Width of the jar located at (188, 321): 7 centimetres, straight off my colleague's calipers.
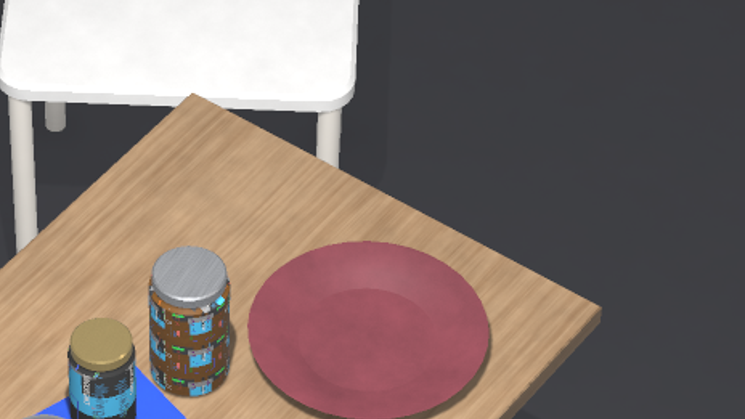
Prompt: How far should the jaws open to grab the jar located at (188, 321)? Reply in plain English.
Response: Edge to edge, the jar located at (188, 321) spans 7 centimetres.

